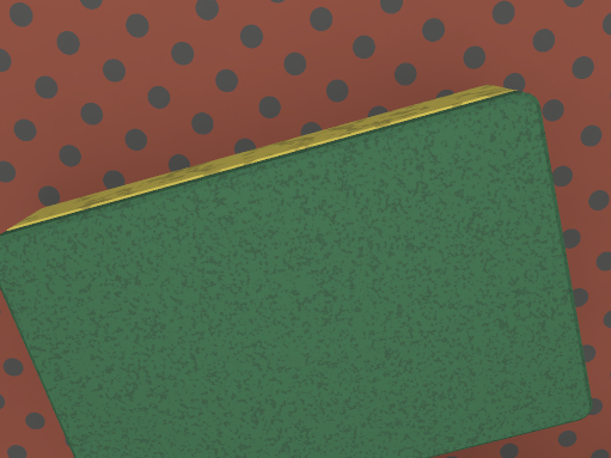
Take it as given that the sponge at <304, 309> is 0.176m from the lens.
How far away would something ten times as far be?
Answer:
1.76m
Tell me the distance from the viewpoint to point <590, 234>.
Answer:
0.208m
